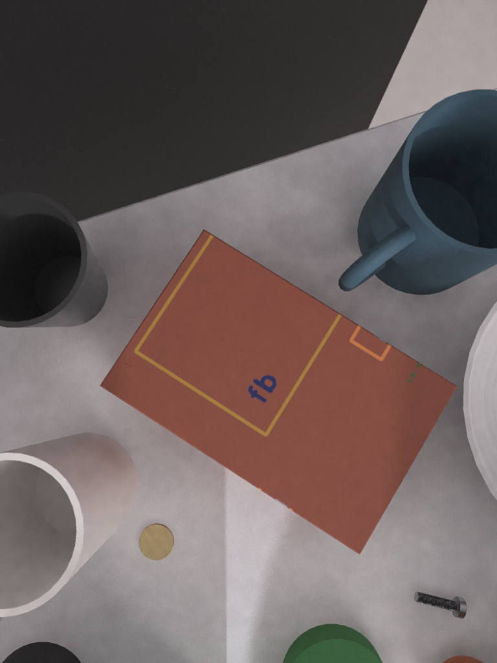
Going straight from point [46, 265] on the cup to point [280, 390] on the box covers 18 cm.
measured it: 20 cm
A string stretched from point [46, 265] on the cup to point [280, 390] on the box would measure 20 cm.
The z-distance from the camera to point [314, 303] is 30 cm.
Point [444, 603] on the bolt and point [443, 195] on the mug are 29 cm apart.
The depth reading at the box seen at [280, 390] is 29 cm.
